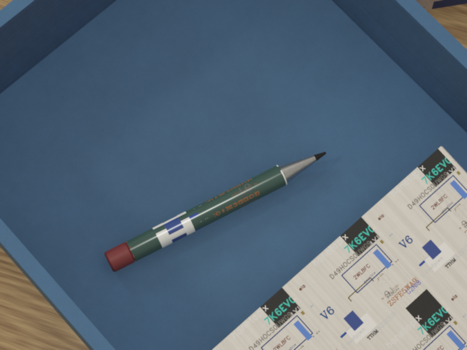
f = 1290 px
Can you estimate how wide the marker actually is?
1.3 cm
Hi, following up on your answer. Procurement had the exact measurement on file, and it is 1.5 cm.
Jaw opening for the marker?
1.5 cm
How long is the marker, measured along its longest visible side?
16.8 cm
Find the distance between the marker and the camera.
87.9 cm
